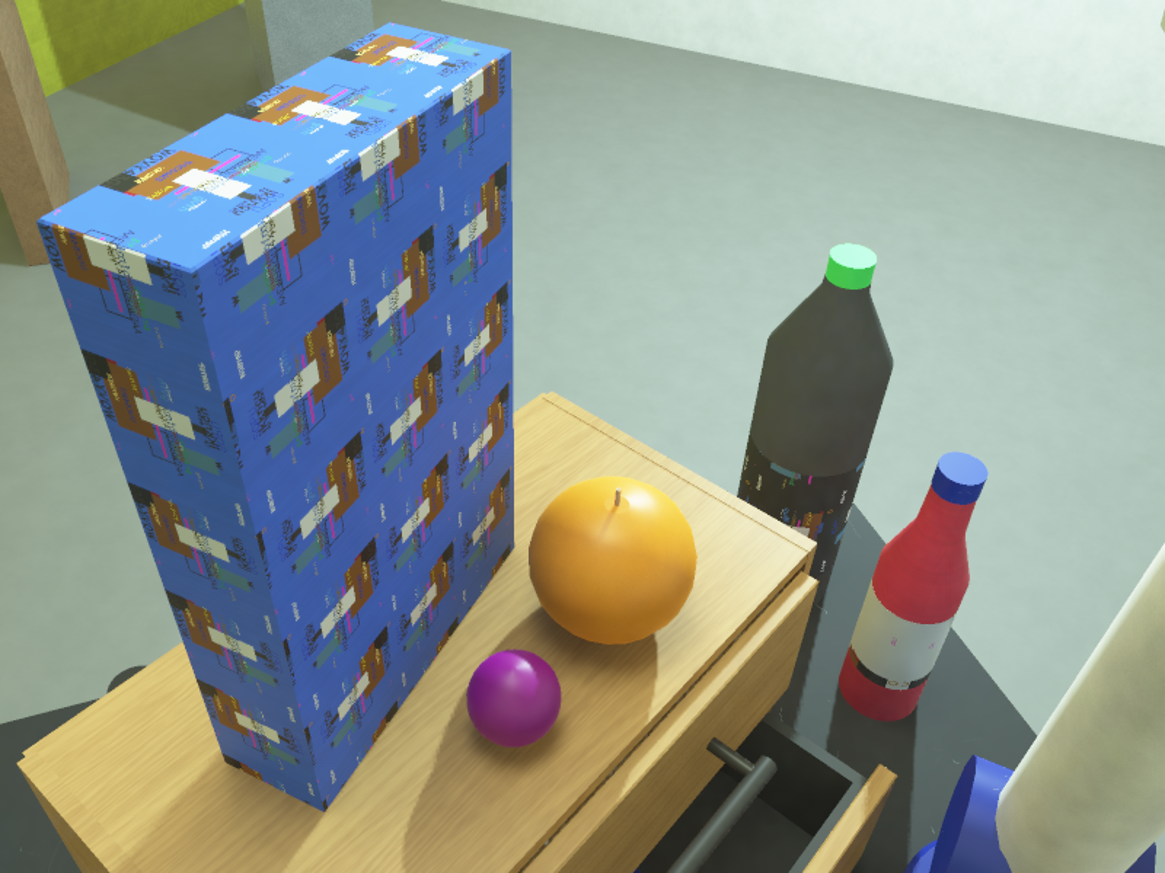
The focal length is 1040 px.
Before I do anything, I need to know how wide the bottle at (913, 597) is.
2.2 inches
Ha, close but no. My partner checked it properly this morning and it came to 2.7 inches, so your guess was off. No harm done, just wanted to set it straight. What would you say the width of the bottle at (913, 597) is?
2.7 inches
